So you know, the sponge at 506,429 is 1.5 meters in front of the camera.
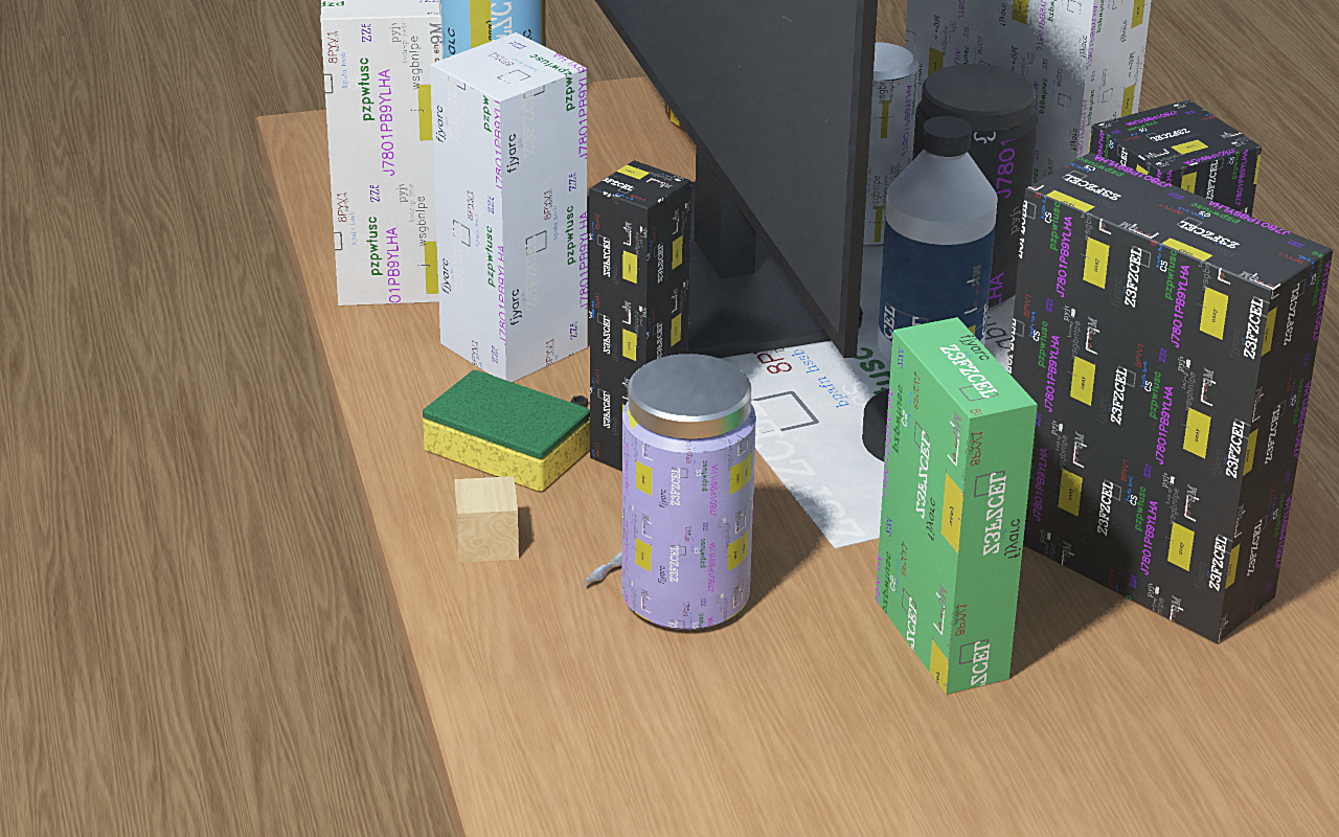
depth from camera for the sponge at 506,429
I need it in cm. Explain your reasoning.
Depth ~ 150.0 cm (your figure)
So the depth is 150.0 cm.
